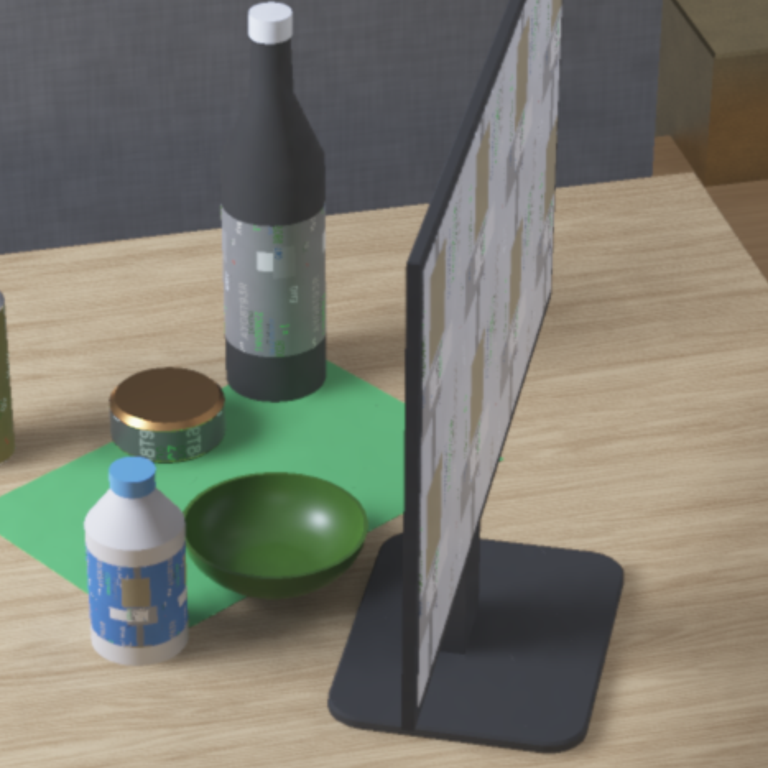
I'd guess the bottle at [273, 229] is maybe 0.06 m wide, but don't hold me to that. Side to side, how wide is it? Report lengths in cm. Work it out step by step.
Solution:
Depth: about 236.8 cm
Edge pixels: (221, 203), (324, 202)
Span in the image = sqrt((324 - 221)^2 + (203 - 202)^2) = 103 px
Focal length: about 3280 px
Actual span = depth * span in the image / focal length = 236.8 * 103 / 3280 = 7.4 cm
